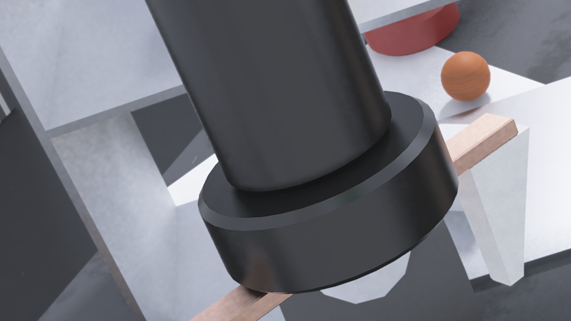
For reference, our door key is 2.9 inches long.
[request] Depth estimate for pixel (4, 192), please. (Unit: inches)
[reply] 119.5 inches
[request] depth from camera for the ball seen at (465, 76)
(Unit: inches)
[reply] 48.7 inches
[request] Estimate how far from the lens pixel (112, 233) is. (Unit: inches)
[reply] 41.6 inches
